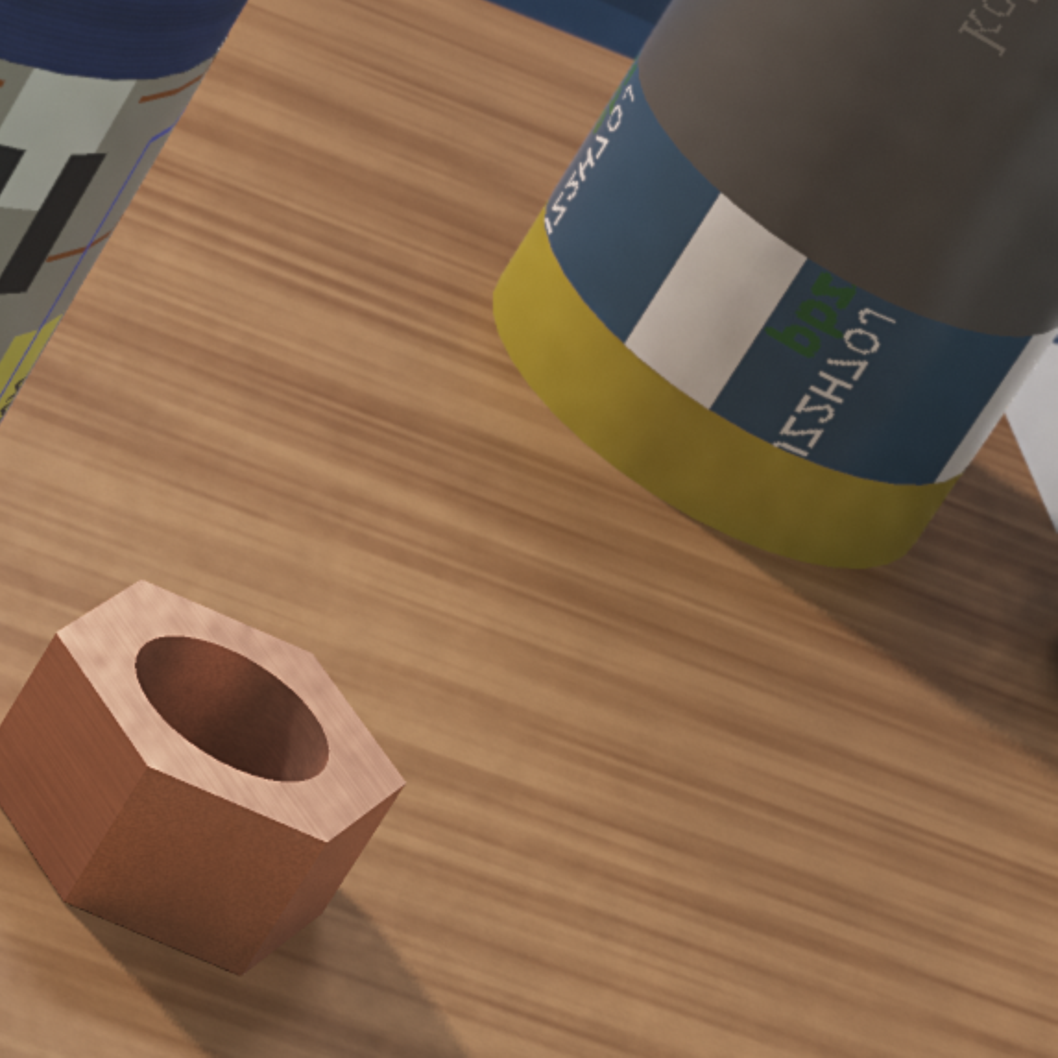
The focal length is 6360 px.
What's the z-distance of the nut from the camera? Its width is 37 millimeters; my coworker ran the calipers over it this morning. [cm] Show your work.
Physical size ≈ 3.7 cm (your figure)
Opposite edges: (28, 681), (346, 873)
Size in the image = √((346 − 28)² + (873 − 681)²) = 371 px
Distance = focal length × physical size ÷ size in the image = 6360 × 3.7 ÷ 371 = 63.4 cm
